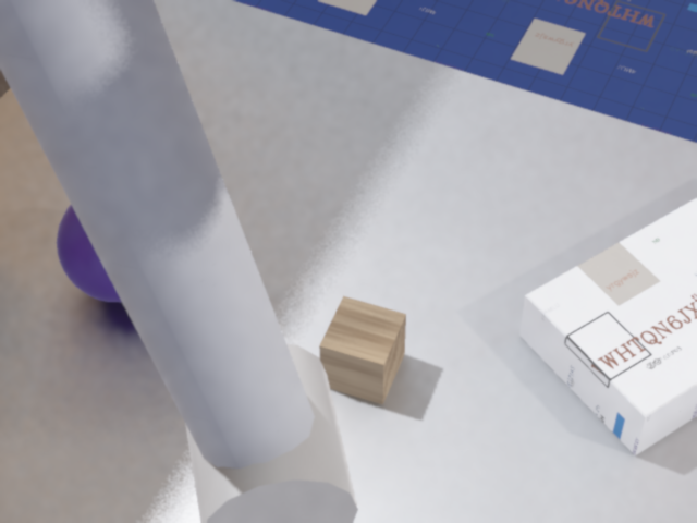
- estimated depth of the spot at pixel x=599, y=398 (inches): 30.1
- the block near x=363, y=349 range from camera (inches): 30
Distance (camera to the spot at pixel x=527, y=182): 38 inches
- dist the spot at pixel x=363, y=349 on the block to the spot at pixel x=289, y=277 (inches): 4.1
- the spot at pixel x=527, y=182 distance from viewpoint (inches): 38
